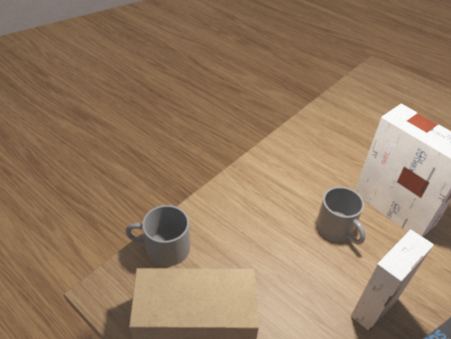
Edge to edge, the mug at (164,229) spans 4.3 in.
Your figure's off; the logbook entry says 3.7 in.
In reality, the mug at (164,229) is 3.7 in wide.
